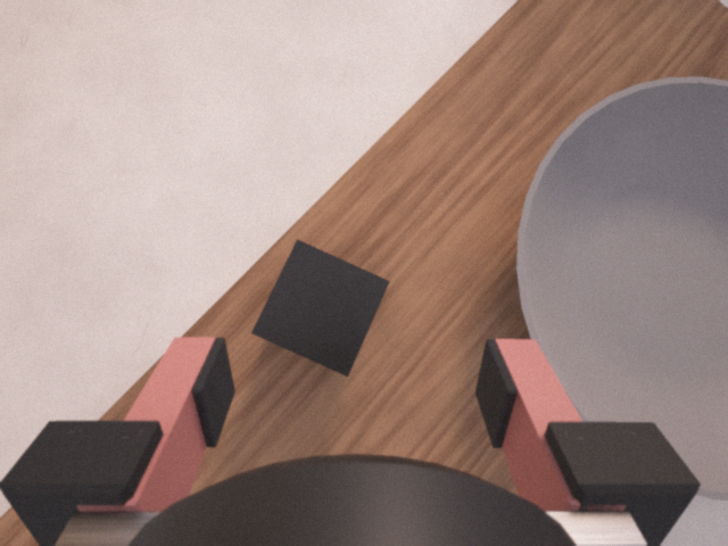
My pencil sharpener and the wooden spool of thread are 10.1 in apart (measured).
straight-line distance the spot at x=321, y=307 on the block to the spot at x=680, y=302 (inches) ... 7.2
